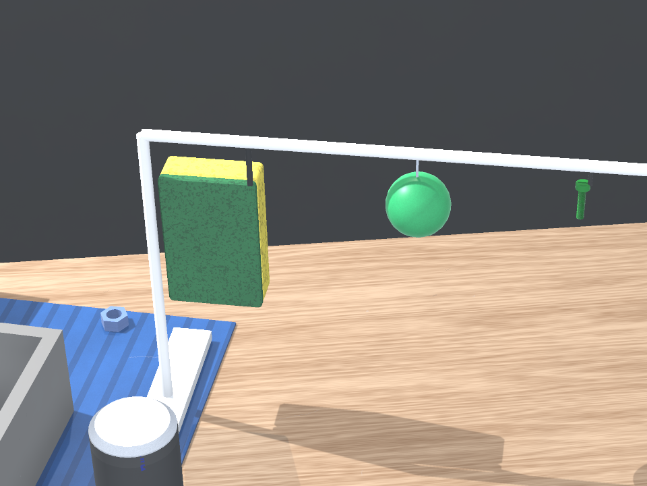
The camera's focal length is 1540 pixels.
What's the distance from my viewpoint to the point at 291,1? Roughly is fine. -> ~58 inches.
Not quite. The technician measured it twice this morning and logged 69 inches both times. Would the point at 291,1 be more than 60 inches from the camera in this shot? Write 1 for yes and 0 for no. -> 1
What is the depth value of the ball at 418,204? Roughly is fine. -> ~46 inches.
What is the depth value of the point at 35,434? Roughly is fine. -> ~50 inches.
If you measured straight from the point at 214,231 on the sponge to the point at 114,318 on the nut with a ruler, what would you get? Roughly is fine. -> ~10 inches.
